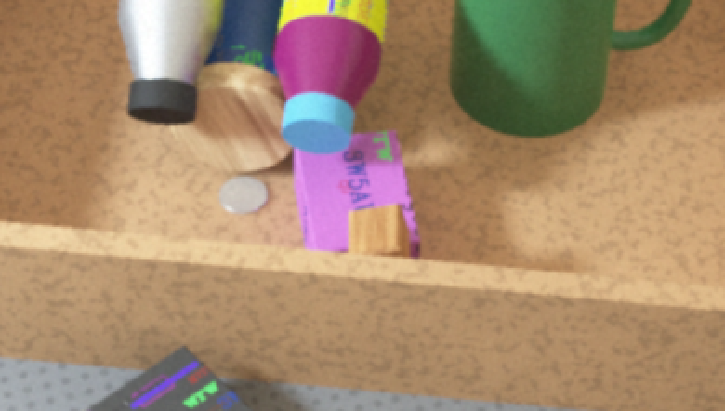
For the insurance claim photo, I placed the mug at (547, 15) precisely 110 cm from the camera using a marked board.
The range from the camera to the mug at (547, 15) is 110 cm.
